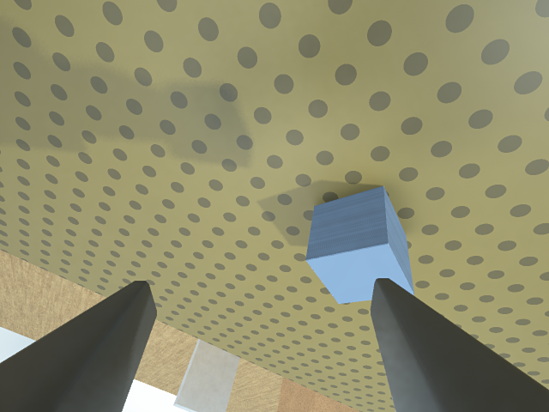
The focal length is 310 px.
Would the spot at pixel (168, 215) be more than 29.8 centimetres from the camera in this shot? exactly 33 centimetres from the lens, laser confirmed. Yes
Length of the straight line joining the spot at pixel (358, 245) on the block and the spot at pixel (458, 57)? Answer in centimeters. 12.9
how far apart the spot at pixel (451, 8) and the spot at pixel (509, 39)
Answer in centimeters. 3.7
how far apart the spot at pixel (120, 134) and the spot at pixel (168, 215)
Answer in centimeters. 9.6
